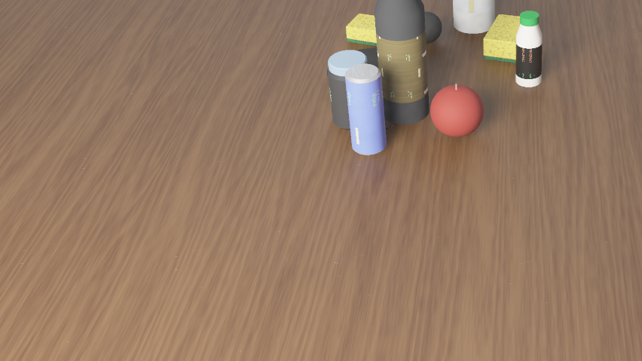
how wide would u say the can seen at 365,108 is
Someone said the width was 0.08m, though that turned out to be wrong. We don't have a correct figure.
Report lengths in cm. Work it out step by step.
Depth ≈ 142.1 cm
Endpoints: (348, 111), (383, 108)
Size in the image = √((383 − 348)² + (111 − 108)²) = 35 px
Focal length ≈ 970 px
True size = depth × size in the image / focal length = 142.1 × 35 / 970 = 5.1 cm
